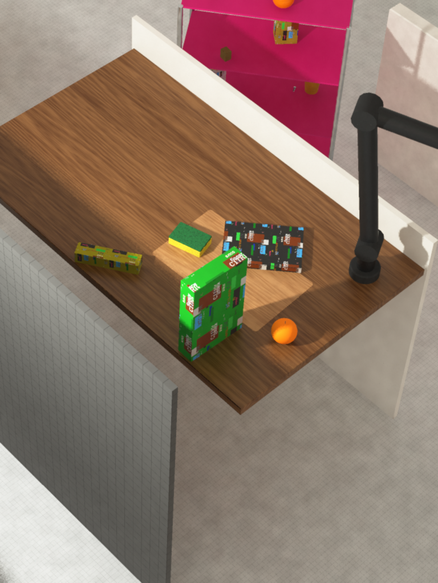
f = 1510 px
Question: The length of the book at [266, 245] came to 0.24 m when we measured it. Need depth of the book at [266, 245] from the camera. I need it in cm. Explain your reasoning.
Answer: True size = 24.0 cm (from the question)
Edges: (223, 243), (302, 250)
Size in the image = √((302 − 223)² + (250 − 243)²) = 79 px
Distance = focal length × true size ÷ size in the image = 1510 × 24.0 ÷ 79 = 458.7 cm
